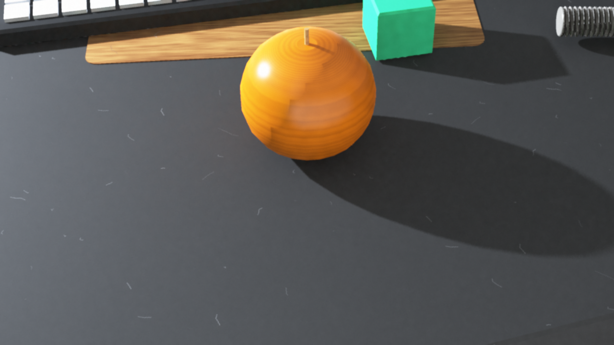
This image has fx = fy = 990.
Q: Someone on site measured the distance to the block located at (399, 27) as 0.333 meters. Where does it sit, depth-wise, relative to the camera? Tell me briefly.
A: 0.333 meters.
